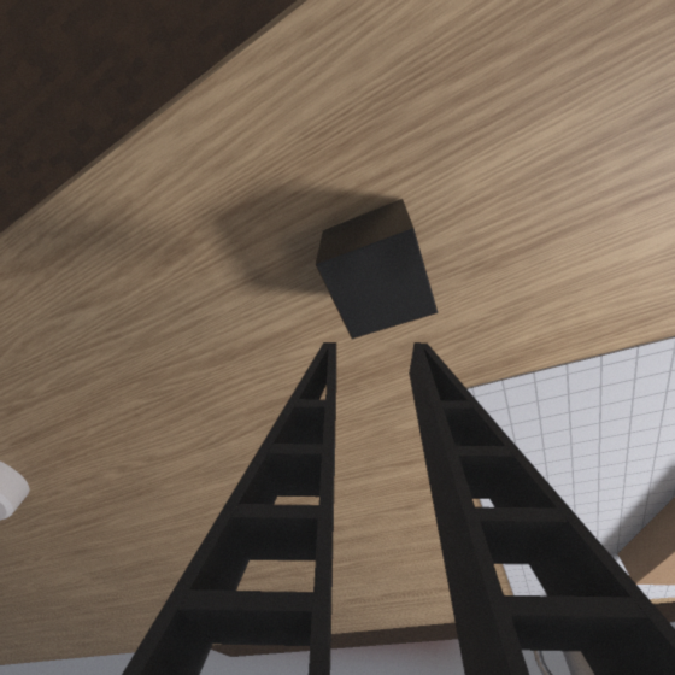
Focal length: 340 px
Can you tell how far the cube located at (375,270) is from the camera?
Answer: That's 12.9 cm.
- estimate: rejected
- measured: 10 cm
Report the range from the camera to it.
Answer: From what you told me, 10 cm.
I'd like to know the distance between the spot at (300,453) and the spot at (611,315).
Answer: Straight line: 14.6 cm.
